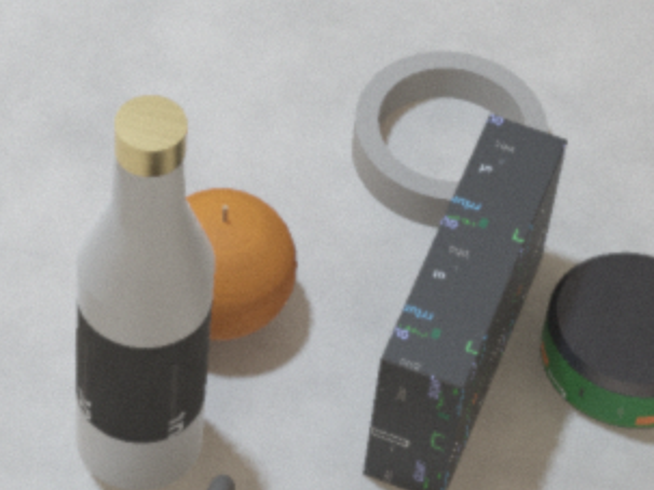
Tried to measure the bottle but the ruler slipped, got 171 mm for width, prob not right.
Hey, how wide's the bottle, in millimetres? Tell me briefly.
roughly 59 mm
